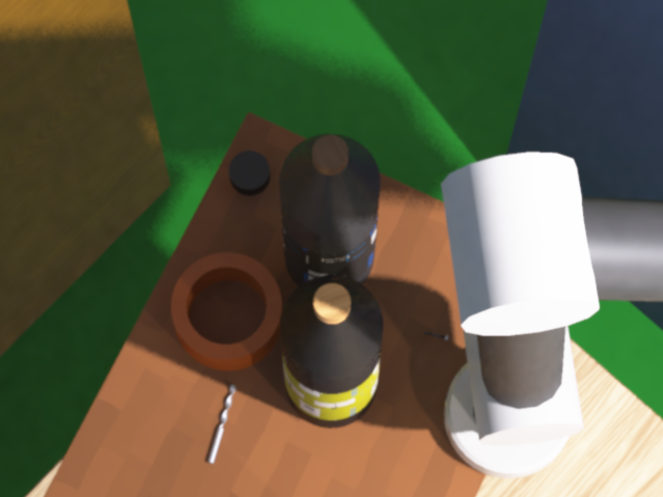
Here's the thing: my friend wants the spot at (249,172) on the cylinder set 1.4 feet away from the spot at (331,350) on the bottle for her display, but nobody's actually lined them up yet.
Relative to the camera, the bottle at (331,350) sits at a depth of 5.5 feet.
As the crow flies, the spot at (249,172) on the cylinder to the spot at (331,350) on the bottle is 1.1 feet.
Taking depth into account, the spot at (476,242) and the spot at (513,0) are 5.7 feet apart.
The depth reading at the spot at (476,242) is 4.3 feet.
